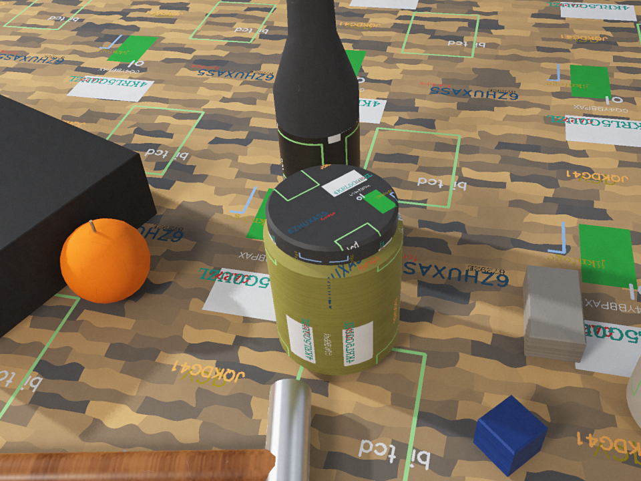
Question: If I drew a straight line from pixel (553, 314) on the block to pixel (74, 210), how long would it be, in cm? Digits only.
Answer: 35.7

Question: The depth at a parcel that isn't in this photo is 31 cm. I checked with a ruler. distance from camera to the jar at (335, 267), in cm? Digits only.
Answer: 37.4

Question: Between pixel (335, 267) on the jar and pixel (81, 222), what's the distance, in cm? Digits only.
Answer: 23.8

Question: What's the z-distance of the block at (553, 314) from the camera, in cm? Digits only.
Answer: 44.6

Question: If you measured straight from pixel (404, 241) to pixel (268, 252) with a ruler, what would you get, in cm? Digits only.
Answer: 17.6

